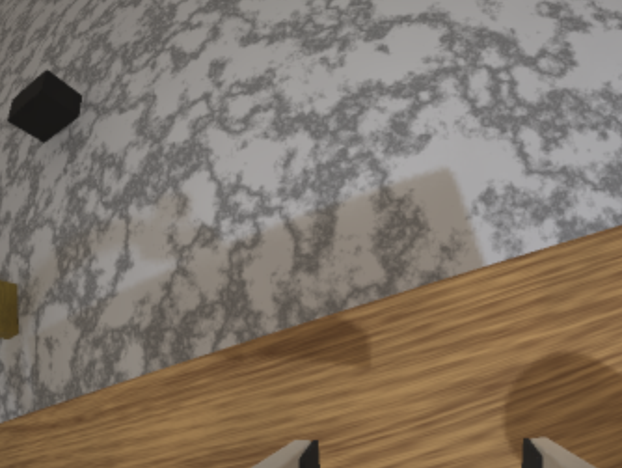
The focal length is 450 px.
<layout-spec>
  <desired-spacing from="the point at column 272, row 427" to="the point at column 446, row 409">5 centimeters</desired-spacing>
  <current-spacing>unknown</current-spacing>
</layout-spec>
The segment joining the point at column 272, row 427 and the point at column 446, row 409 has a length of 10 centimeters.
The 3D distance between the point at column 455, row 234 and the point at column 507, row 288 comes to 81 centimeters.
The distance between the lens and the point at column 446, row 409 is 22 centimeters.
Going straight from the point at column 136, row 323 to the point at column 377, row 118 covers 90 centimeters.
